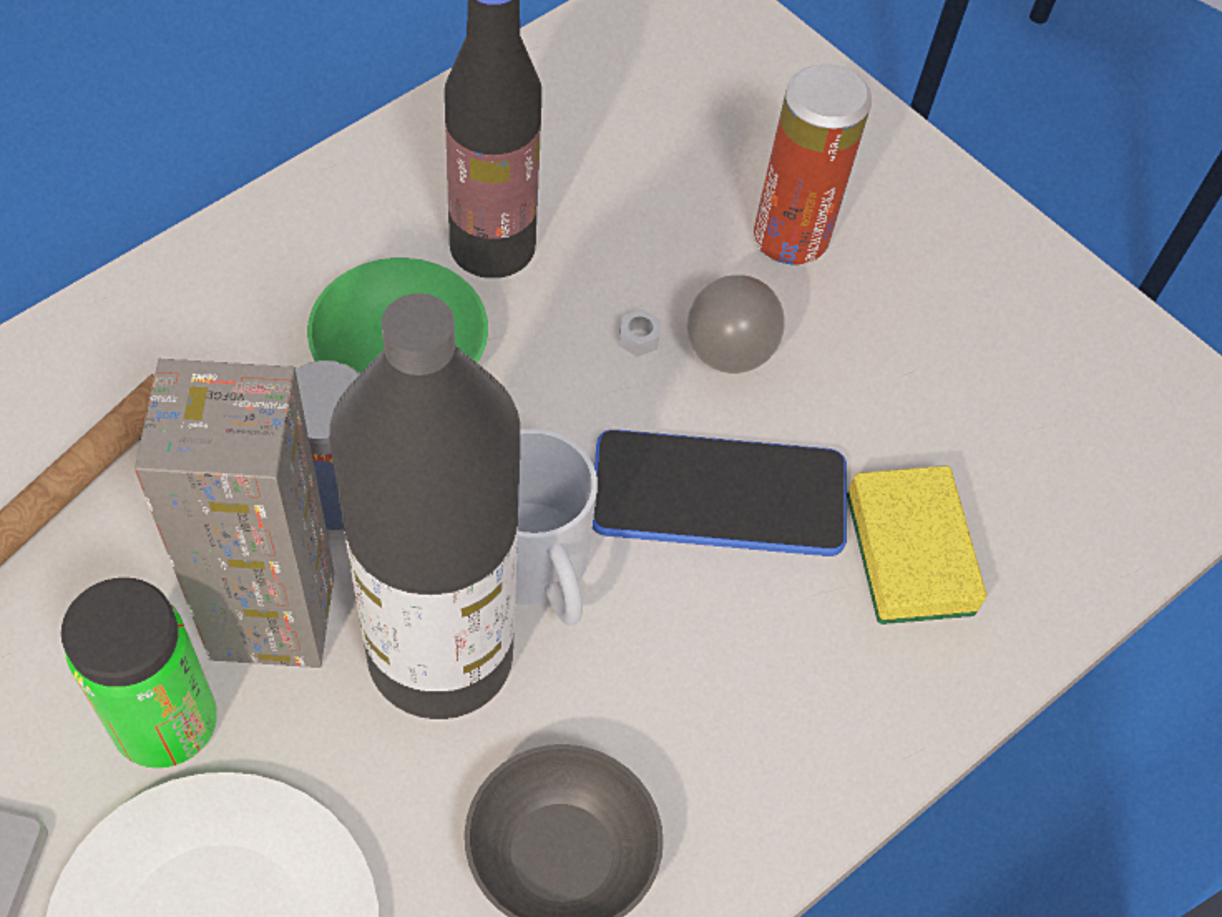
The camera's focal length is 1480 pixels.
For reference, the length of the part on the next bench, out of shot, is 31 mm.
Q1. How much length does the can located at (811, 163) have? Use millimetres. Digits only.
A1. 134

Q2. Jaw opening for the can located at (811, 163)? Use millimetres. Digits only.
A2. 50

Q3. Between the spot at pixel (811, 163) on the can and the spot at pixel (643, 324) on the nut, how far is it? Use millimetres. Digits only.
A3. 146

